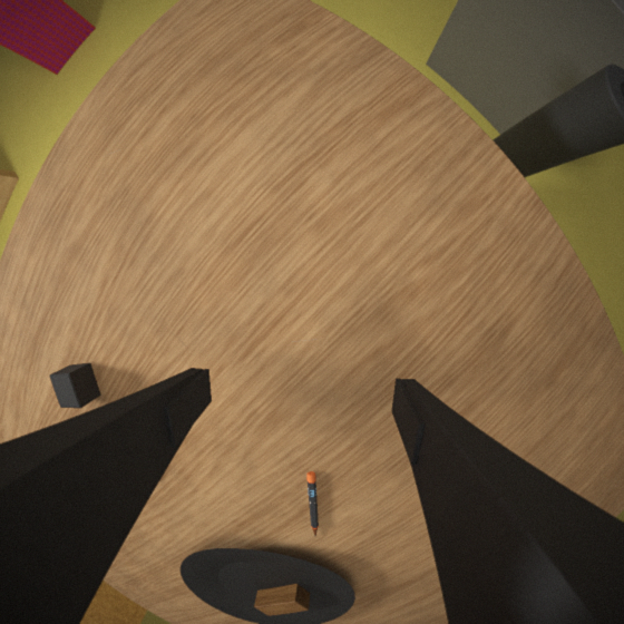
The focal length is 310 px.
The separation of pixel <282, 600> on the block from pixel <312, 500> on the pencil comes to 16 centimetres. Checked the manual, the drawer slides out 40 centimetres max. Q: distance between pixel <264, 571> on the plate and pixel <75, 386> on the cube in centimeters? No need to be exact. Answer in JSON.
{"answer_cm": 26}
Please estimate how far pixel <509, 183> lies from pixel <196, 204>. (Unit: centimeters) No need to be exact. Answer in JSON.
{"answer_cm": 22}
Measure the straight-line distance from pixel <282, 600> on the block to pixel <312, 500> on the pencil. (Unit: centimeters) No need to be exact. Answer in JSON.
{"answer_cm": 16}
